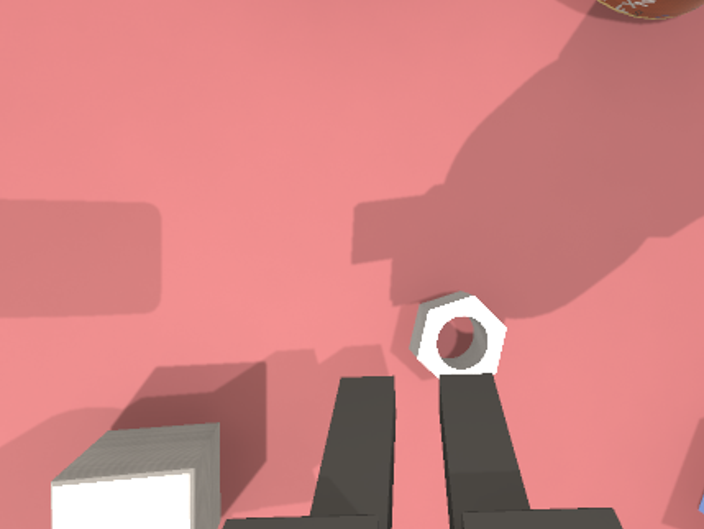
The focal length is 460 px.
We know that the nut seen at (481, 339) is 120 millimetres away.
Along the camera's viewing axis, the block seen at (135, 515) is 98 millimetres out.
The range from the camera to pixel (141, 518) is 98 millimetres.
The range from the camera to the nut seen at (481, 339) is 120 millimetres.
